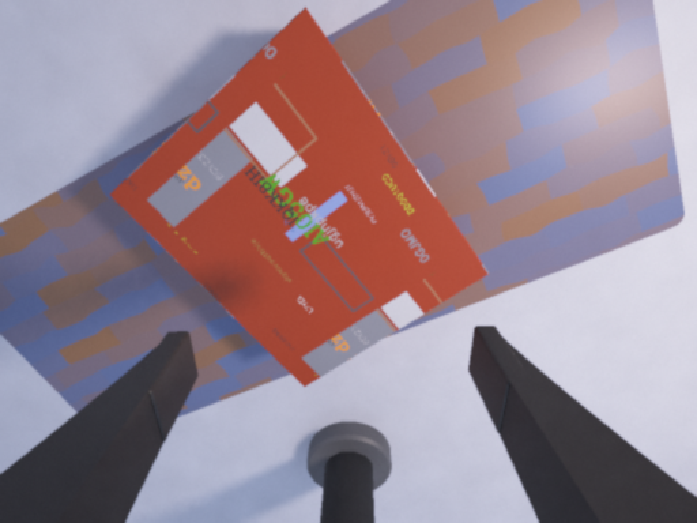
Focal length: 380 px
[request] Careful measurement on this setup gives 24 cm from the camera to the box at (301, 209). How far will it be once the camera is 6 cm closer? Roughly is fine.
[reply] 18 cm
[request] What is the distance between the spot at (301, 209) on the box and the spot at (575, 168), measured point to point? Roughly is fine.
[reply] Approximately 22 cm
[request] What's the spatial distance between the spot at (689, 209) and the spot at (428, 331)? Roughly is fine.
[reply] Approximately 23 cm
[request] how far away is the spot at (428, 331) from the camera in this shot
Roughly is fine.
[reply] Approximately 36 cm
